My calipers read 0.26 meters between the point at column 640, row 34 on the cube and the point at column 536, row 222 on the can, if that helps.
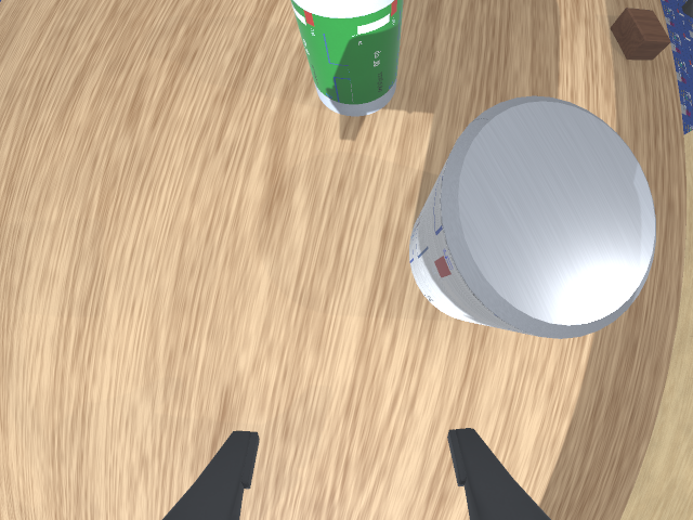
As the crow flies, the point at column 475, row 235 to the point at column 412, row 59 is 0.196 meters.
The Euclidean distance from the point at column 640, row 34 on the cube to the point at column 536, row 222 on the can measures 0.26 meters.
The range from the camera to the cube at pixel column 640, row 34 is 0.21 meters.
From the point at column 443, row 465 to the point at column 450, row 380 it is 0.057 meters.
